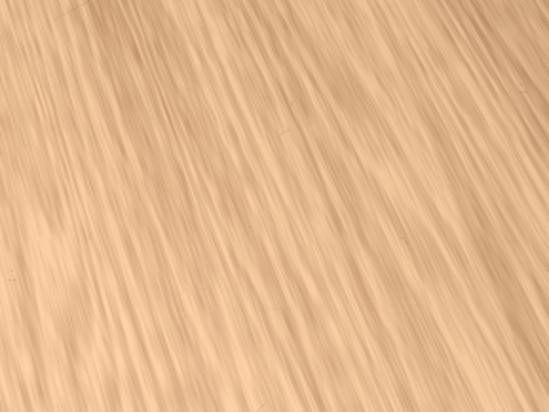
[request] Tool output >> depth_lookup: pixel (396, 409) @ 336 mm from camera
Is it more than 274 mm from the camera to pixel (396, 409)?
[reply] Yes.
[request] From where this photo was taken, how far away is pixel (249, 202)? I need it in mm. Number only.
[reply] 388
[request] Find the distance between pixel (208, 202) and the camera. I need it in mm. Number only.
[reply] 391
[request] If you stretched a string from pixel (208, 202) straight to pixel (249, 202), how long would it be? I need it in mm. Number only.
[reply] 16
